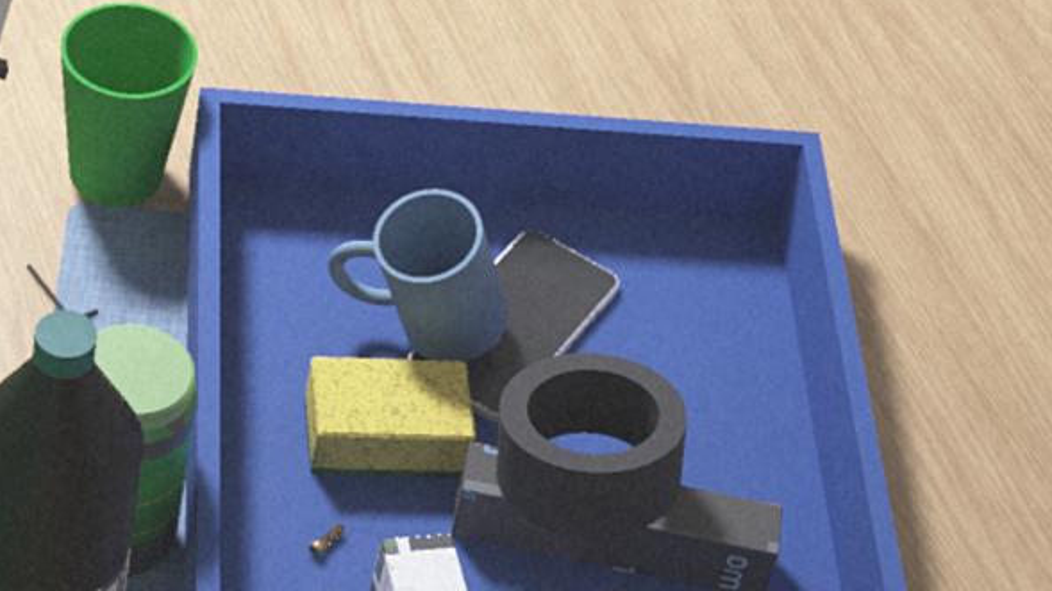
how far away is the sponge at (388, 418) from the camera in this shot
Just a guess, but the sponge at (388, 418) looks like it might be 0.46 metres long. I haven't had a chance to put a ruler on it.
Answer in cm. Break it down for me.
Real size ~ 9.8 cm
Edges: (305, 416), (471, 419)
Size in the image = sqrt((471 - 305)**2 + (419 - 416)**2) = 166 px
Focal length ~ 3130 px
Depth = focal length * real size / size in the image = 3130 * 9.8 / 166 = 184.8 cm
